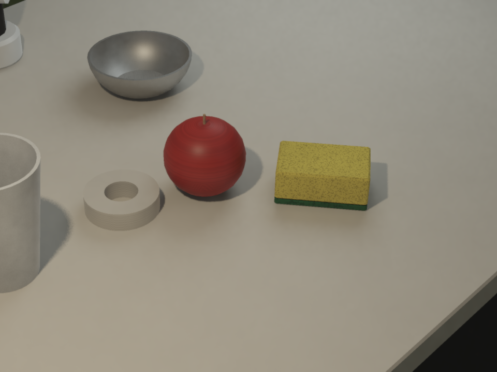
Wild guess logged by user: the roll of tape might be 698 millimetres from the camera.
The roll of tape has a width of 70 millimetres.
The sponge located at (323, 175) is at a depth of 882 millimetres.
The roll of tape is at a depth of 873 millimetres.
